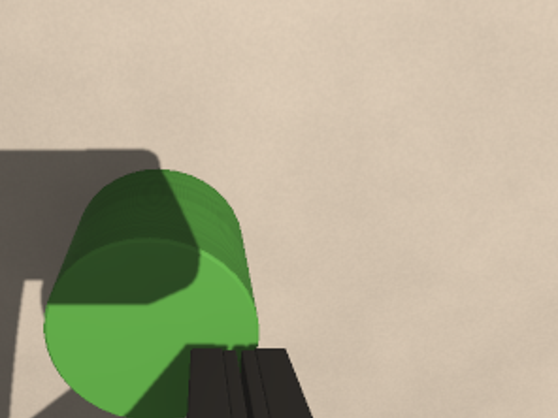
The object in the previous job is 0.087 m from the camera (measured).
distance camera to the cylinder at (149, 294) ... 0.093 m
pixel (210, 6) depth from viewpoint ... 0.106 m
